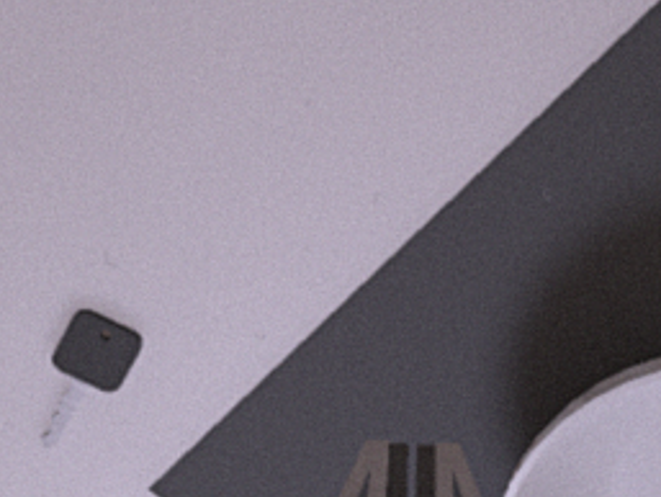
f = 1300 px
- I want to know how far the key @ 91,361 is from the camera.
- 484 mm.
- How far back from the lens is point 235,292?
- 471 mm.
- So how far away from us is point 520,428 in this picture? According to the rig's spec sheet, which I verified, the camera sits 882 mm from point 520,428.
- 882 mm.
